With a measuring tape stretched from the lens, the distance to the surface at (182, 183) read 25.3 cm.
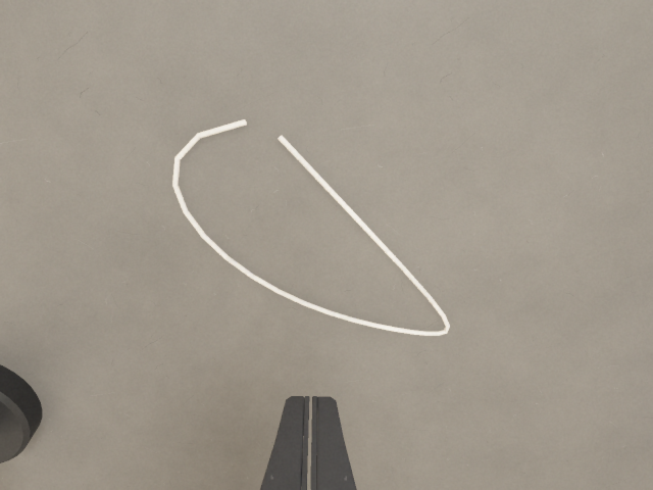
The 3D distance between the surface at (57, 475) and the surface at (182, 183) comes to 27.7 cm.
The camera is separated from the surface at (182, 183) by 25.3 cm.
